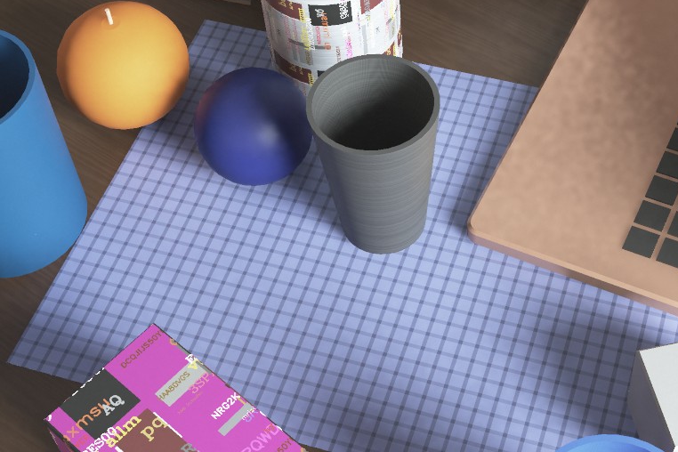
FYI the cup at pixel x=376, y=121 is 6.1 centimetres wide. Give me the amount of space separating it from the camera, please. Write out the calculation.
Physical size ≈ 6.1 cm (from the question)
Edge pixels: (324, 170), (436, 135)
Apparent size = √((436 − 324)² + (170 − 135)²) = 117 px
Focal length ≈ 1300 px
Distance from the camera = focal length × physical size / apparent size = 1300 × 6.1 / 117 = 67.8 cm
